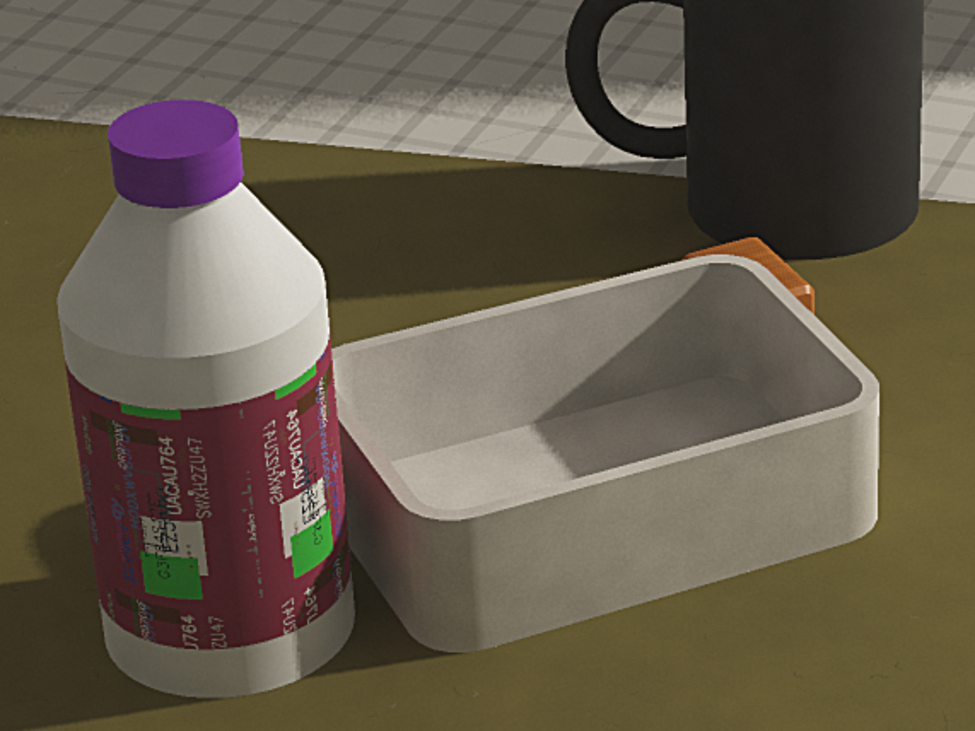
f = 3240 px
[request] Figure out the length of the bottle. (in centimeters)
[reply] 15 cm
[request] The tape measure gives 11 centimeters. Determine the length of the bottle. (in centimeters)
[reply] 11 cm
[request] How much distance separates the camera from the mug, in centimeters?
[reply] 70.5 cm
